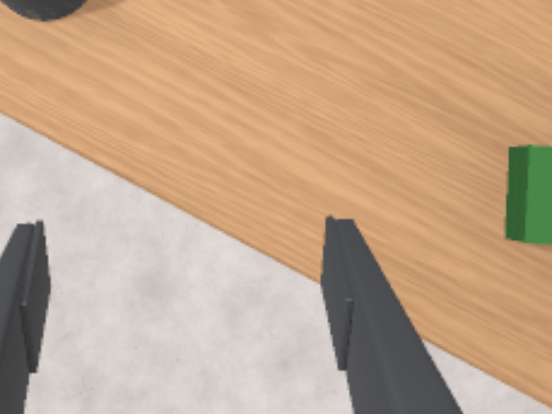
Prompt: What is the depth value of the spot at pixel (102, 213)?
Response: 1244 millimeters.

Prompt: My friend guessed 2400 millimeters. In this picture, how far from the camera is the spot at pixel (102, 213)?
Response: Close to 1244 millimeters.

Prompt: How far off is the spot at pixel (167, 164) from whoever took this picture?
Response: About 432 millimeters.

